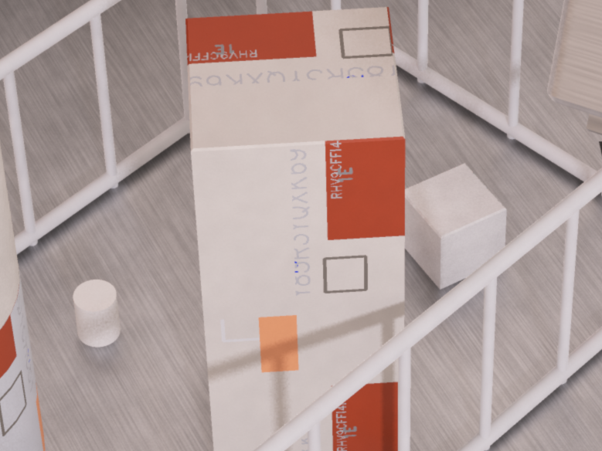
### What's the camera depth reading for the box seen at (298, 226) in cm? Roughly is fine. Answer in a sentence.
That's 95 centimetres.

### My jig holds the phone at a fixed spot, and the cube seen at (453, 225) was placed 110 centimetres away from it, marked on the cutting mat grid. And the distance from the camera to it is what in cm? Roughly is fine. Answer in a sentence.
The stated value is 110 centimetres.

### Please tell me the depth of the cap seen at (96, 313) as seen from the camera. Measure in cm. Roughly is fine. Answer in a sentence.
That's 109 centimetres.

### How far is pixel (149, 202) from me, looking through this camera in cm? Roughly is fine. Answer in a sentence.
It's 116 centimetres away.

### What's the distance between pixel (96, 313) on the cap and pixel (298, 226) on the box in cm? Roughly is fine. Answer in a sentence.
I get 17 centimetres.

